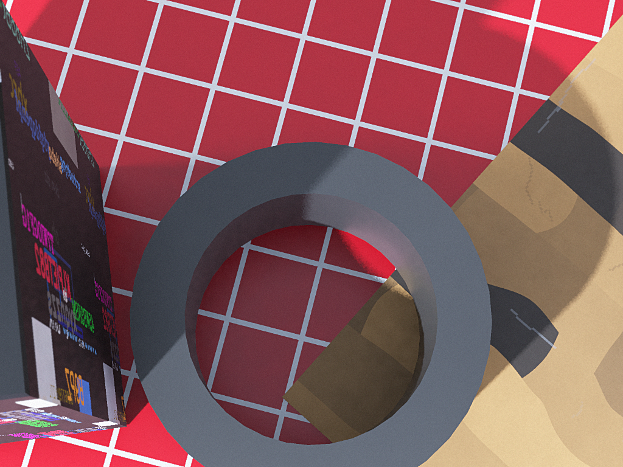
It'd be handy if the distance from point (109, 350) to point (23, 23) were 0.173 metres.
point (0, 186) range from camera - 0.256 metres
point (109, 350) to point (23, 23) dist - 0.127 metres
